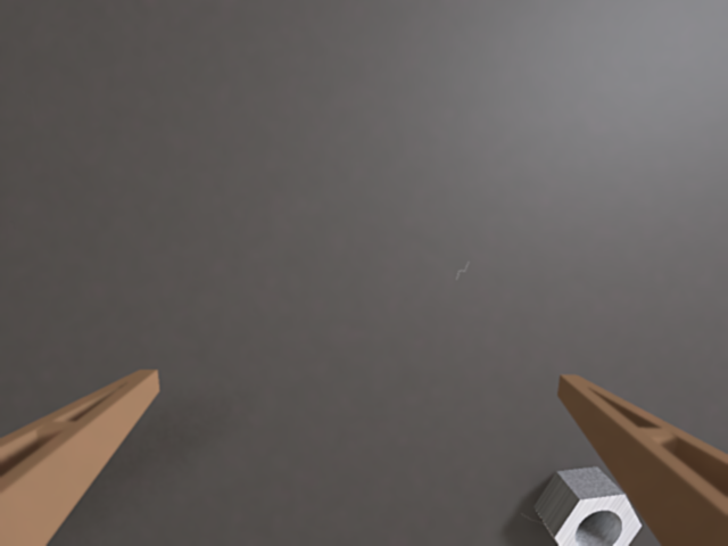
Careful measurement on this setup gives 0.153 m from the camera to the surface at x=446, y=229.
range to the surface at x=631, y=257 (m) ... 0.165
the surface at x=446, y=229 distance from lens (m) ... 0.153
